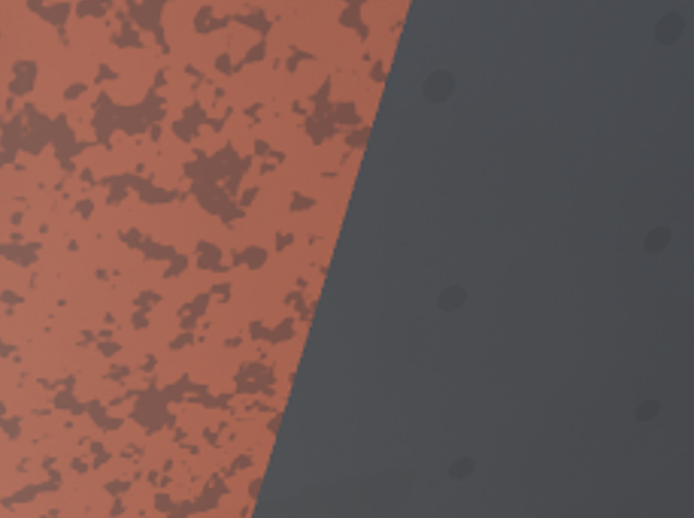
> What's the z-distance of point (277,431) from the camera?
Approximately 170 millimeters.
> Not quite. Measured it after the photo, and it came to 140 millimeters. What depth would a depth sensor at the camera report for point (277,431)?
140 millimeters.
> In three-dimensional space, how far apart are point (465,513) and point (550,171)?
Straight line: 56 millimeters.
